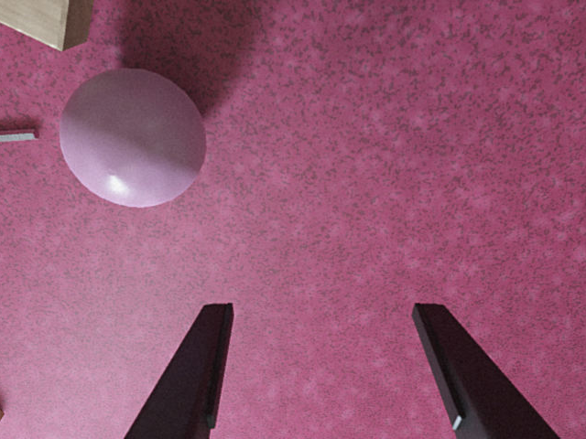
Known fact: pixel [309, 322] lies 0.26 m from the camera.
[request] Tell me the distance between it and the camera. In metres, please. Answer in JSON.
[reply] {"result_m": 0.26}
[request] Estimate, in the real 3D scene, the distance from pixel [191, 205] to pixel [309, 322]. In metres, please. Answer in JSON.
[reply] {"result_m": 0.124}
